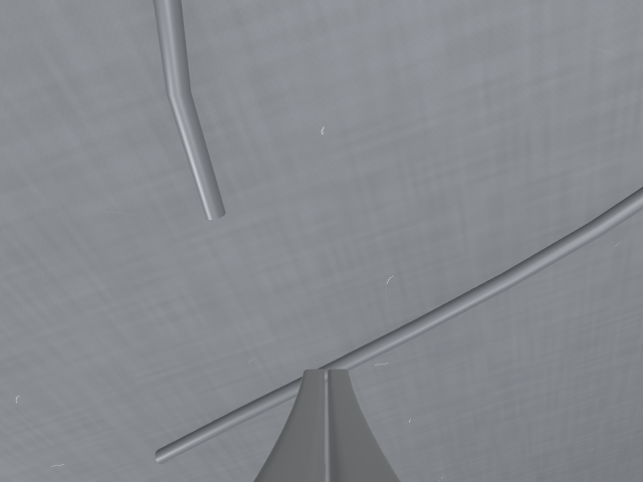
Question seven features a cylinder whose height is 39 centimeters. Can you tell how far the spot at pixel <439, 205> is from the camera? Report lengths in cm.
Looks like 14.1 centimeters.
